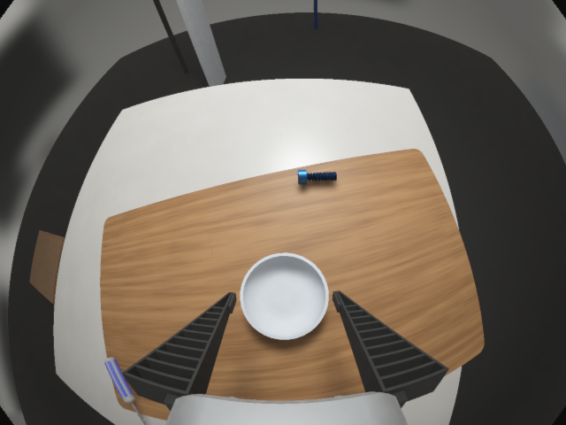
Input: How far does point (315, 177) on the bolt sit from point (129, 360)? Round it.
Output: 36 cm.
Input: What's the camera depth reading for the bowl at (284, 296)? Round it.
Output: 21 cm.
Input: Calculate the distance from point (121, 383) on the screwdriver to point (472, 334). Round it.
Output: 47 cm.
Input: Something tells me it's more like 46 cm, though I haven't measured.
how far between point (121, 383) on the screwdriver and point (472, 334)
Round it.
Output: 47 cm.
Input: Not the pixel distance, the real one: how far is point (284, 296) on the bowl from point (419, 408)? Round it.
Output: 23 cm.
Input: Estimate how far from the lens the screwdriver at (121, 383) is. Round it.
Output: 16 cm.
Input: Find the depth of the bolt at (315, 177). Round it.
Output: 25 cm.
